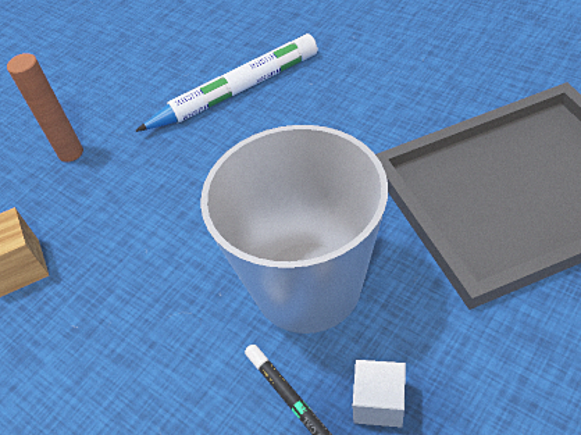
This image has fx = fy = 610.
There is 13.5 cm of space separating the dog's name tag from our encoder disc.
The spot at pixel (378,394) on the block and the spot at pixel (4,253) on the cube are 21.7 cm apart.
